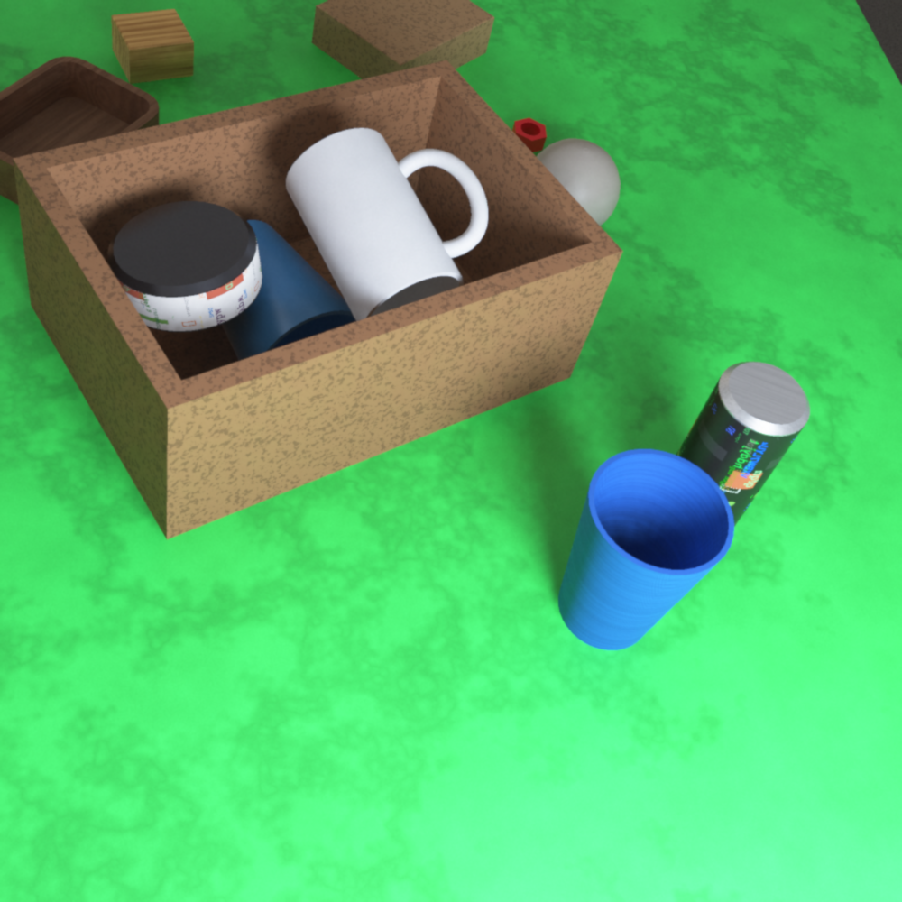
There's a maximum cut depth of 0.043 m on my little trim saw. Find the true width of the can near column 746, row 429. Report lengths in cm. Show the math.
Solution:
Depth ≈ 66.2 cm
Edges: (701, 408), (778, 462)
Span in the image = √((778 − 701)² + (462 − 408)²) = 94 px
Focal length ≈ 1180 px
Real span = depth × span in the image / focal length = 66.2 × 94 / 1180 = 5.3 cm
